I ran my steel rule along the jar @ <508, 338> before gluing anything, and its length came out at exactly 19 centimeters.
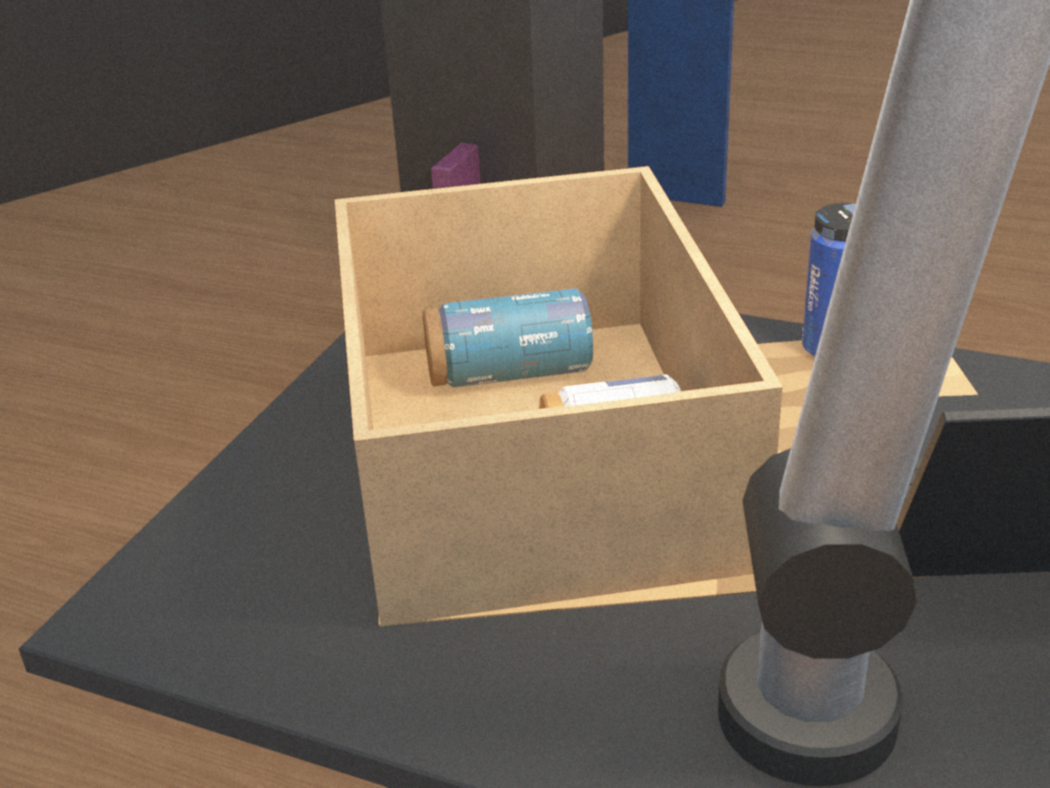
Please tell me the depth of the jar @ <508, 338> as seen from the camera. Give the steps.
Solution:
Actual size ≈ 19.0 cm, as given
Edge pixels: (426, 348), (591, 328)
Size in pixels = sqrt((591 - 426)^2 + (348 - 328)^2) = 166 px
Focal length ≈ 1290 px
Depth = focal length * actual size / size in pixels = 1290 * 19.0 / 166 = 147.7 cm
